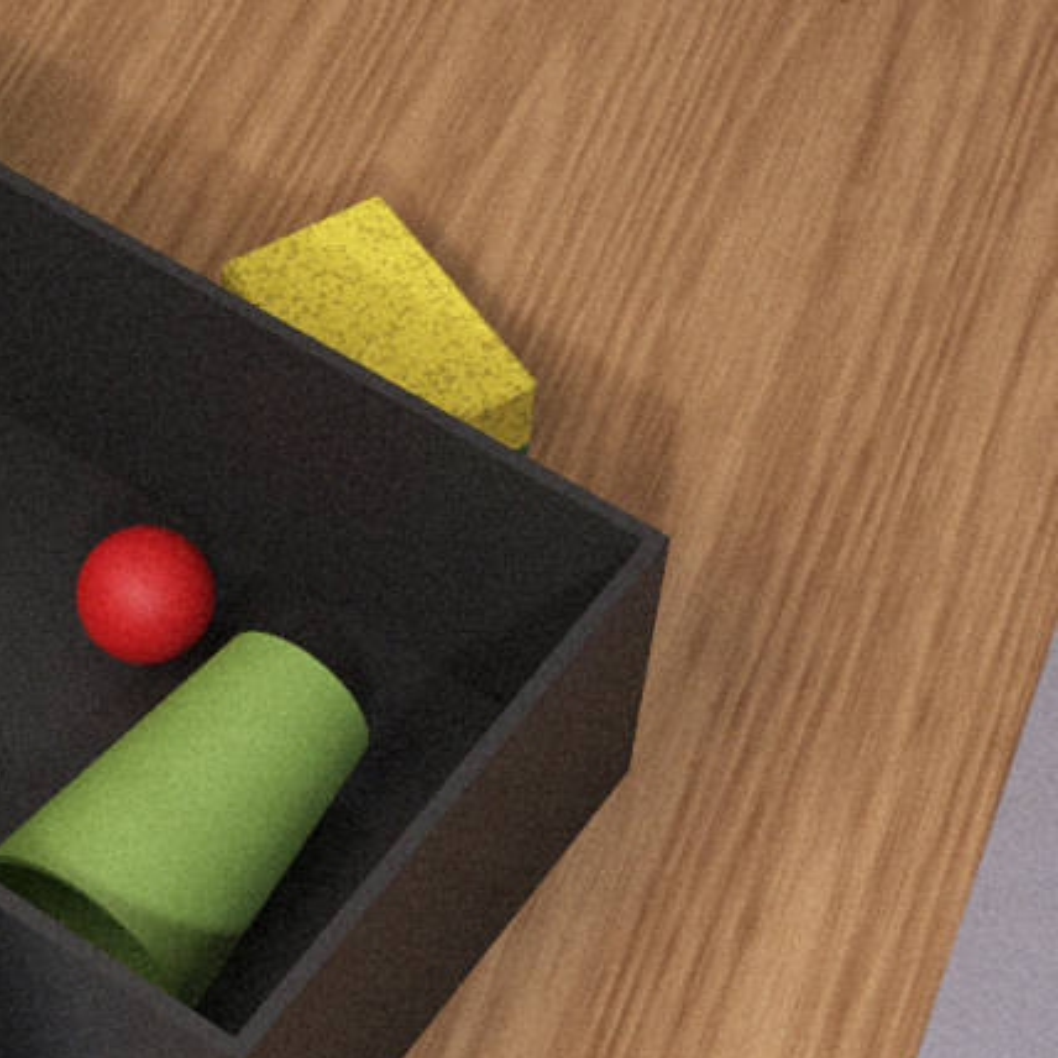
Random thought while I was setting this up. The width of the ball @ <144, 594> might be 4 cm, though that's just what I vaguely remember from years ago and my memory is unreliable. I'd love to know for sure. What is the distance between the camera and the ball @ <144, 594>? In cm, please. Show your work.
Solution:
Physical size ≈ 4.1 cm
Edges: (77, 595), (213, 595)
Apparent size = 213 - 77 = 136 px
Focal length ≈ 3200 px
Distance from the camera = focal length × physical size / apparent size = 3200 × 4.1 / 136 = 96.5 cm
